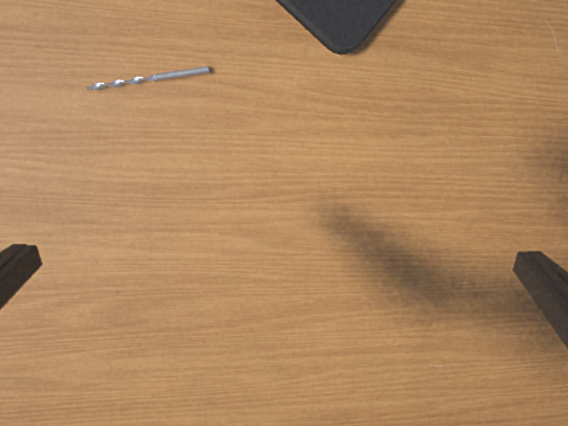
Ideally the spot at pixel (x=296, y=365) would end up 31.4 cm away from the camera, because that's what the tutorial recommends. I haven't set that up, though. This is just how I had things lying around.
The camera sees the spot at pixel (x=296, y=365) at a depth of 23.6 cm.
